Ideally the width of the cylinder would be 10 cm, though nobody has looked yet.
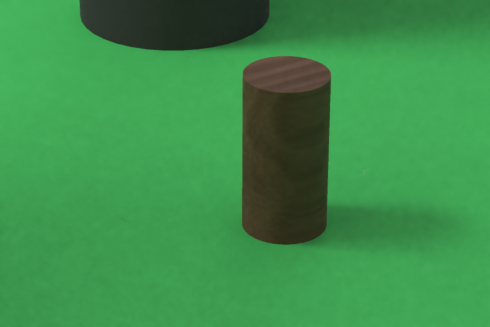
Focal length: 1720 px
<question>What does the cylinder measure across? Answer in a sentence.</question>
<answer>I'd say 3 cm.</answer>
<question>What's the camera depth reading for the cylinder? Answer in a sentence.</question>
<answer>It's roughly 59.5 cm from the lens.</answer>
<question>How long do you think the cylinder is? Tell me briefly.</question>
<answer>6.7 cm, roughly.</answer>
